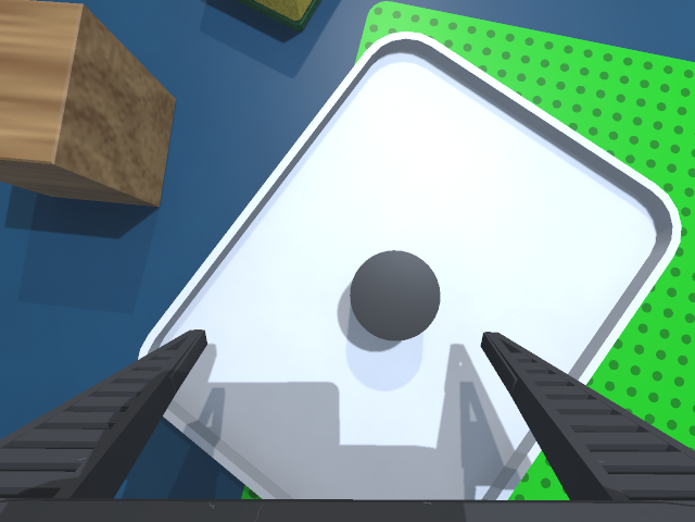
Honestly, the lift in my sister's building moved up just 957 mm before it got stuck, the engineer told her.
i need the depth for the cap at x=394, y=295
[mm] 127 mm
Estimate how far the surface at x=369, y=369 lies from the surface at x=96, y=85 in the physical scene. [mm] 162 mm
